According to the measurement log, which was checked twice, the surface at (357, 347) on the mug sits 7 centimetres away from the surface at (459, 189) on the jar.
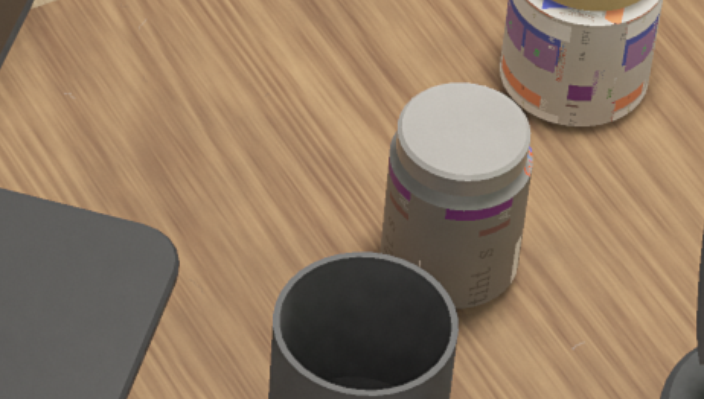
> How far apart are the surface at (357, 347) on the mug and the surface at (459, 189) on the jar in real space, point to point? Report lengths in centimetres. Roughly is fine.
I get 7 centimetres.
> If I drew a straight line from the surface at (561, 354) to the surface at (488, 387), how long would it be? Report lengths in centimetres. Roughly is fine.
3 centimetres
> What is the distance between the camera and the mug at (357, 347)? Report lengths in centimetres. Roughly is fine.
That's 123 centimetres.
